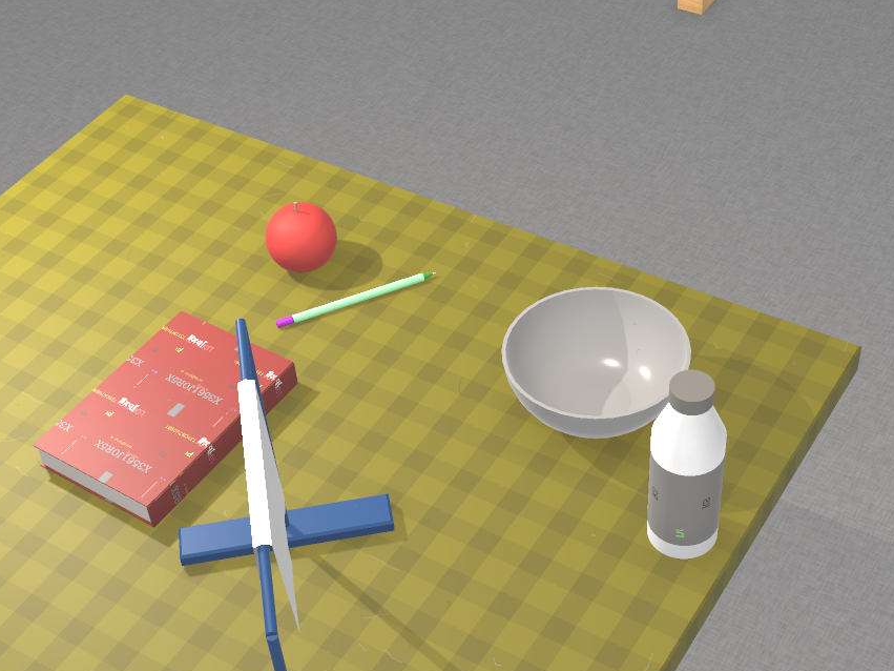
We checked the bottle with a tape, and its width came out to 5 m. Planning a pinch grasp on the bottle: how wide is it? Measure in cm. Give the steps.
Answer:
5 m can't be right, so I'll go by the picture.
Distance from the camera ≈ 105.0 cm
Edges: (650, 461), (722, 466)
Size in the image = √((722 - 650)² + (466 - 461)²) = 72 px
Focal length ≈ 1540 px
Physical size = distance from the camera × size in the image / focal length = 105.0 × 72 / 1540 = 4.9 cm
